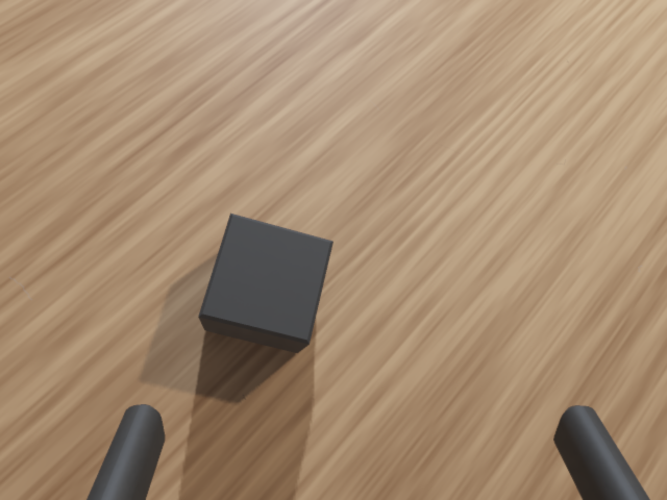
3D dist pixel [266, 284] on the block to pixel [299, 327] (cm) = 1.6
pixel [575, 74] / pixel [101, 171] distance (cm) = 20.8
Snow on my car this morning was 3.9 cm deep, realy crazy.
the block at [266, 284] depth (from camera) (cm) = 14.6
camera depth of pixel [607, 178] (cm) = 21.8
